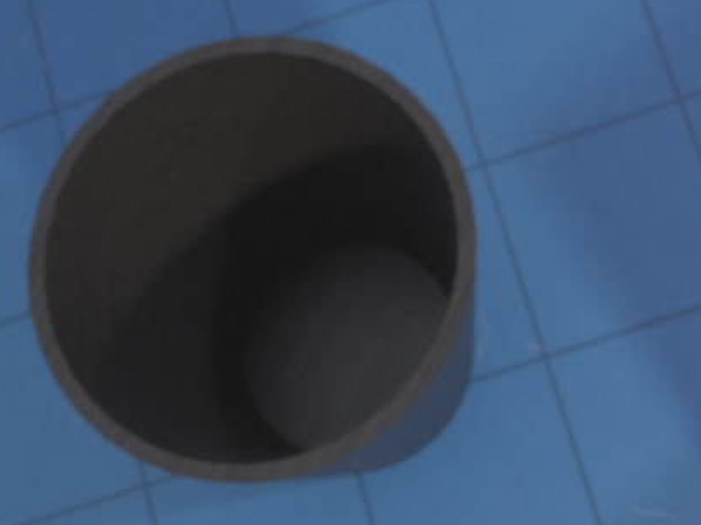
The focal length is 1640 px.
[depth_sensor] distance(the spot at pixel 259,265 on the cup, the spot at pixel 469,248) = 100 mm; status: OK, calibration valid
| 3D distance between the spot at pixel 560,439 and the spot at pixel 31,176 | 141 mm. |
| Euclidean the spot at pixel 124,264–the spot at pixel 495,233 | 93 mm. |
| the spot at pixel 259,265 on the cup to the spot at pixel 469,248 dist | 100 mm. |
